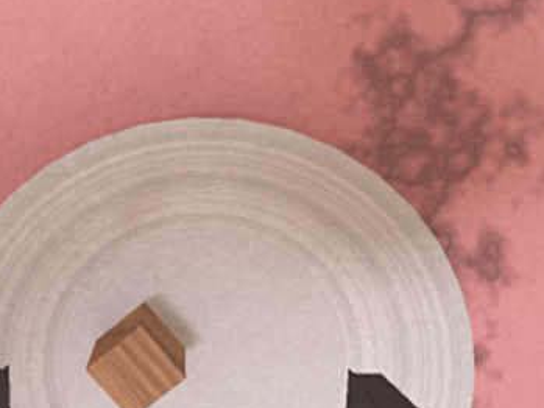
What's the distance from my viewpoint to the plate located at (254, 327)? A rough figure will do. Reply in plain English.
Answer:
The plate located at (254, 327) has a depth from the camera of 10 in.
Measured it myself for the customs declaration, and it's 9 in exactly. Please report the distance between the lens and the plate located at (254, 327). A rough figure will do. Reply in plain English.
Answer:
Seen from the camera, the plate located at (254, 327) lies at a depth of 9 in.
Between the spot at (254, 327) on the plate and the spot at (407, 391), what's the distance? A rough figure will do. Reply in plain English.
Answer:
As the crow flies, the spot at (254, 327) on the plate to the spot at (407, 391) is 3 in.
